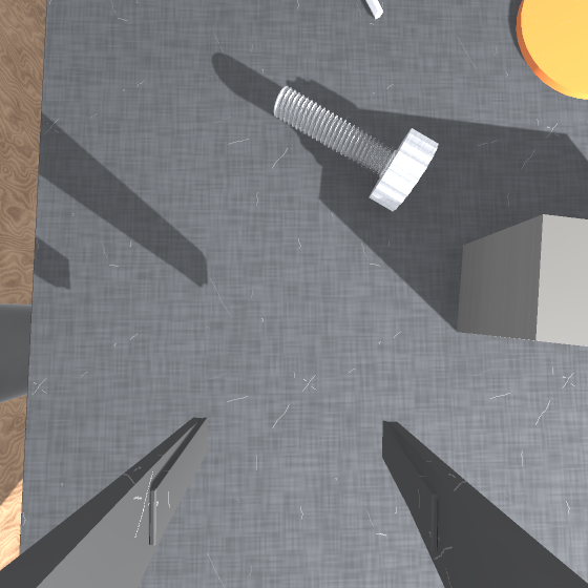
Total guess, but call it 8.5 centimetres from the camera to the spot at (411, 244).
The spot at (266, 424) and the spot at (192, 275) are 9.5 centimetres apart.
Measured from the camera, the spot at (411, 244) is 17.9 centimetres away.
